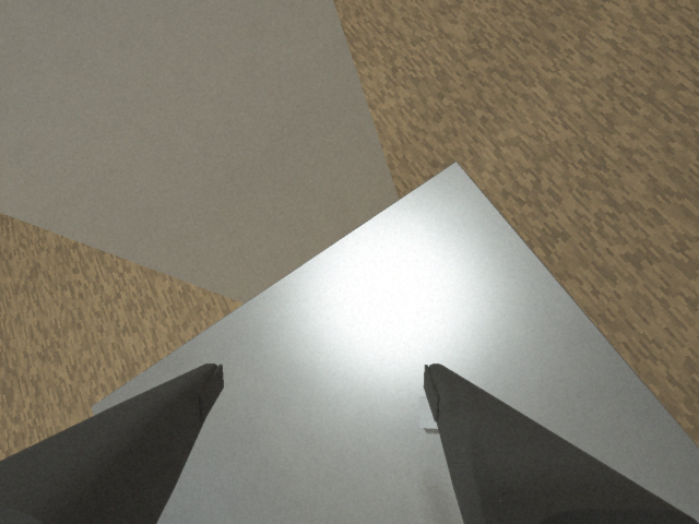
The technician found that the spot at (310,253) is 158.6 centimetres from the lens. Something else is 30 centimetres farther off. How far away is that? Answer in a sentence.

Going by the figure you gave, it's 188.6 centimetres.

